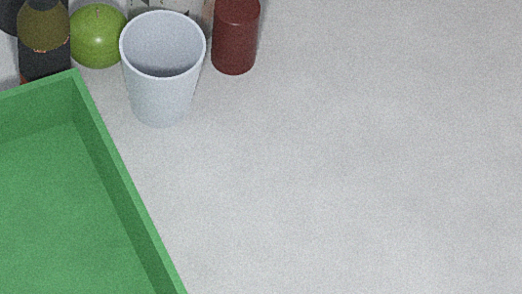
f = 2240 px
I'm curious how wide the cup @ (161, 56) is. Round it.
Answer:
~8 cm
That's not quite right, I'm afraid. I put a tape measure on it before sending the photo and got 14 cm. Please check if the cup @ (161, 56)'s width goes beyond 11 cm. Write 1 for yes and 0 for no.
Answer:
1
